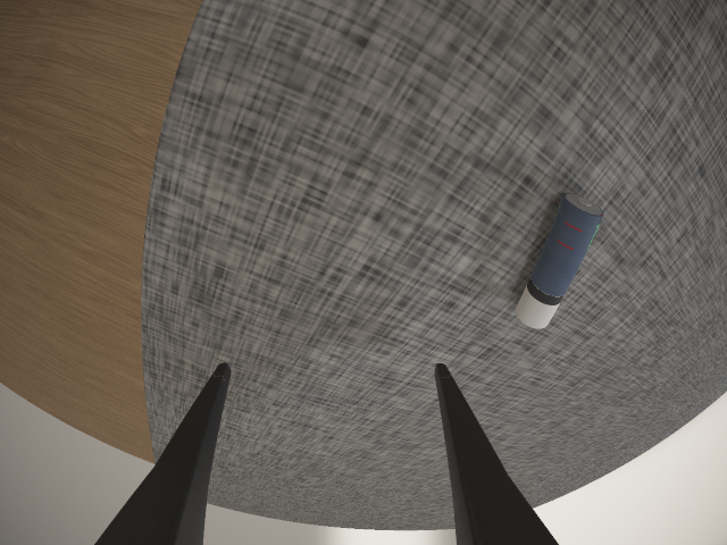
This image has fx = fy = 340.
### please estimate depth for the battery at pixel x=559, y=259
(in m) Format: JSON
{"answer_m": 0.136}

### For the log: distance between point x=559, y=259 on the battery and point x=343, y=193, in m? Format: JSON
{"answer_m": 0.102}

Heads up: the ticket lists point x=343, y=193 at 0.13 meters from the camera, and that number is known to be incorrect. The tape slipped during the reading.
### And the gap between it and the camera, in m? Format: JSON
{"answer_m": 0.137}

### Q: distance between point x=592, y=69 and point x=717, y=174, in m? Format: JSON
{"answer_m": 0.128}

